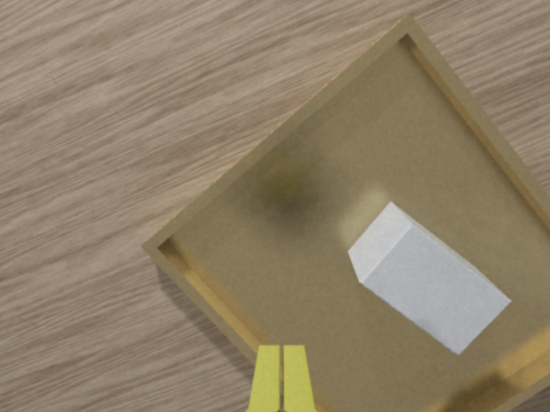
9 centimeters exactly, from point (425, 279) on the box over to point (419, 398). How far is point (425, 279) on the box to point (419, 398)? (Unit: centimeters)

Straight line: 9 centimeters.

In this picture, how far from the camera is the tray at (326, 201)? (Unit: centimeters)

The camera is 22 centimeters from the tray at (326, 201).

